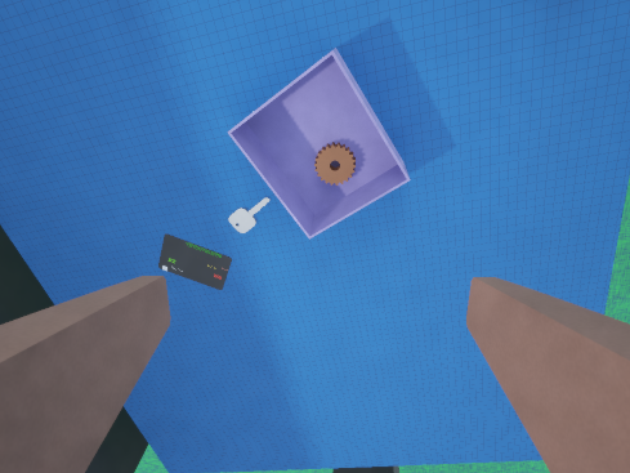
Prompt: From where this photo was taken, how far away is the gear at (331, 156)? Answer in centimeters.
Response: Close to 38.8 cm.

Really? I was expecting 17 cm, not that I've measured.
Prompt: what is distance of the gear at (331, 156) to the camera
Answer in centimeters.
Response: 38.8 cm, roughly.

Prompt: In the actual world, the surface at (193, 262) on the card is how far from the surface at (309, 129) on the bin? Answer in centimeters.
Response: The distance is about 22.1 cm.

